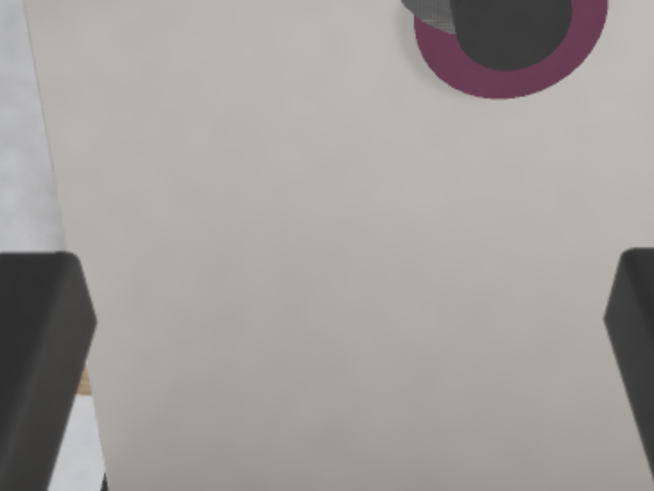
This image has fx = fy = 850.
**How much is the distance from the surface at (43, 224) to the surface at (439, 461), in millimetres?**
1257

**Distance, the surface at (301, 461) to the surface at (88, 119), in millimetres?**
316

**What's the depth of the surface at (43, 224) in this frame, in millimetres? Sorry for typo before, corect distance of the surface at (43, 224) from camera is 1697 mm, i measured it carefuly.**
1697

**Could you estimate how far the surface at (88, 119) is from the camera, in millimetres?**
435

